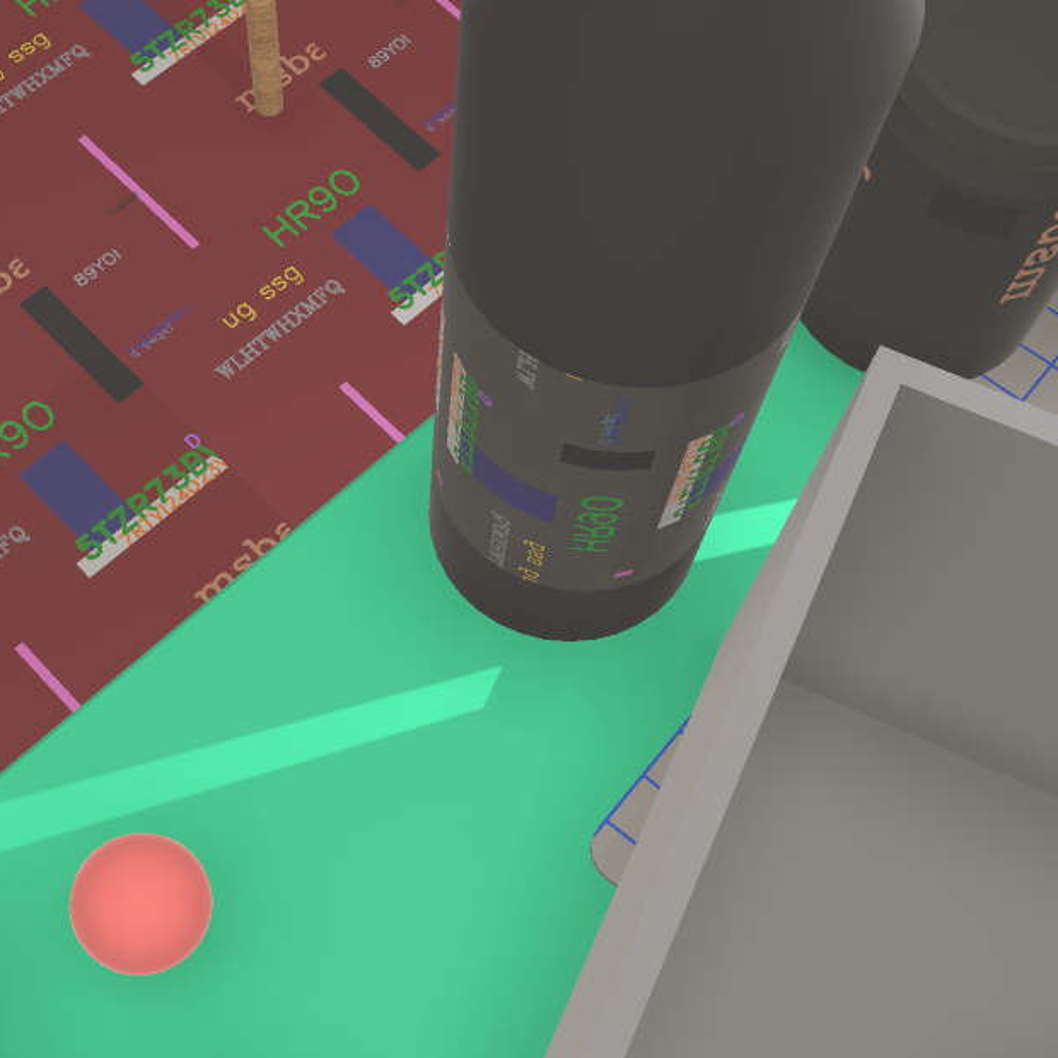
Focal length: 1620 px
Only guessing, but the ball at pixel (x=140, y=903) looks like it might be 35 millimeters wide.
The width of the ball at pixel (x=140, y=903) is 38 millimeters.
